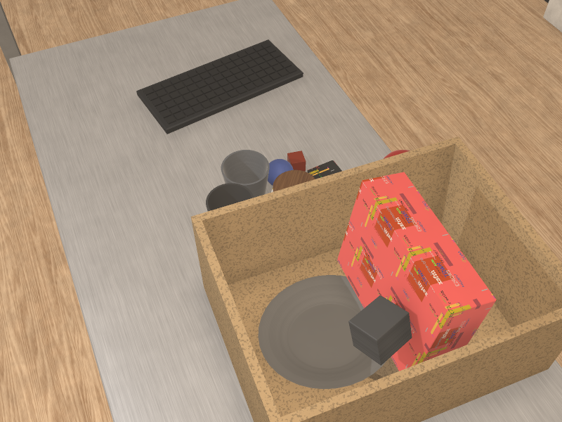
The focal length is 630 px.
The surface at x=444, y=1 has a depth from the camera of 110.9 inches.
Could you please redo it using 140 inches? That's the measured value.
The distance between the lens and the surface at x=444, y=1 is 140 inches.
